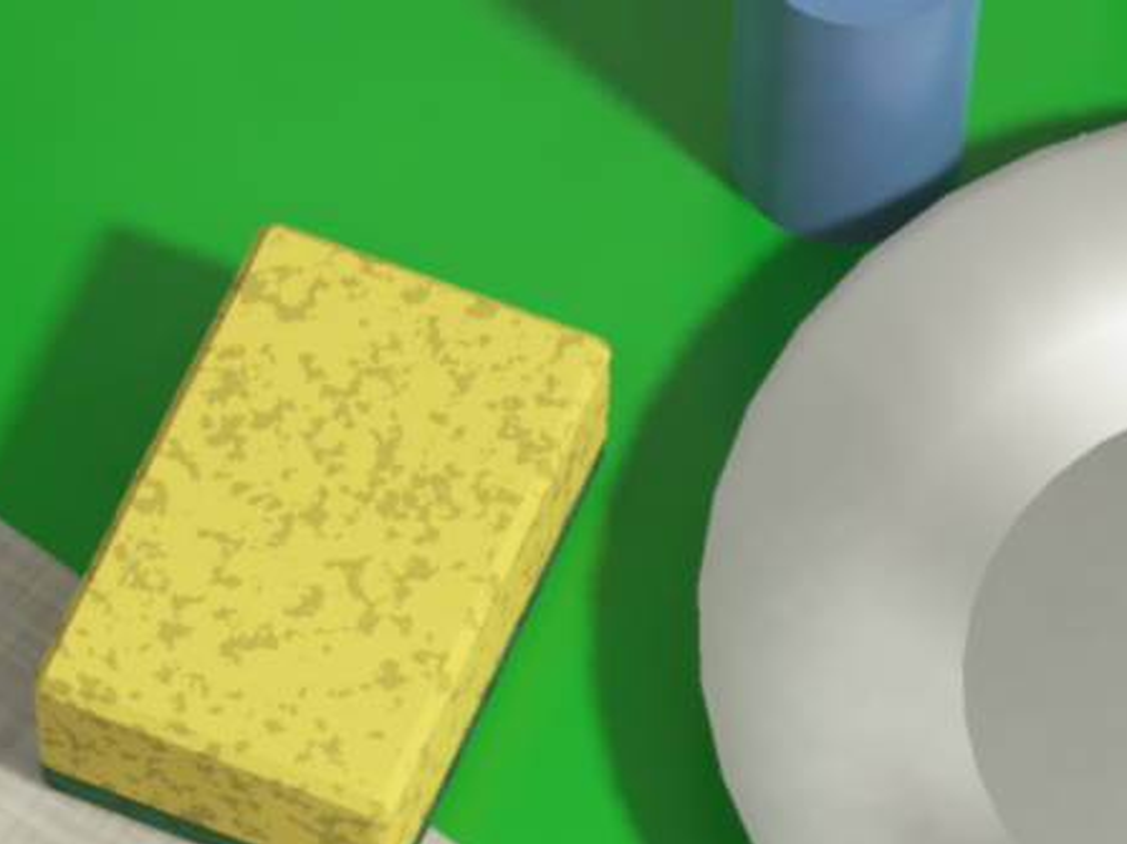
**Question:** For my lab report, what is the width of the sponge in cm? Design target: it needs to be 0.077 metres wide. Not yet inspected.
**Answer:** 6.3

